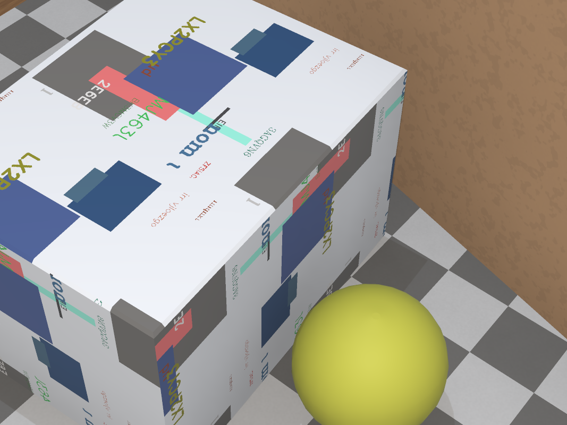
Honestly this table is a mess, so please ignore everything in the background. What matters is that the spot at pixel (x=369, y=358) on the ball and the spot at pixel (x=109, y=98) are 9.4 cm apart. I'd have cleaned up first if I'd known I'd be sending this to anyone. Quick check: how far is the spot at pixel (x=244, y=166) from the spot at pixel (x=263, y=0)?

roughly 12.5 cm

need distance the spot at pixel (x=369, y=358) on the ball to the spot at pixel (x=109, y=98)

9.4 cm

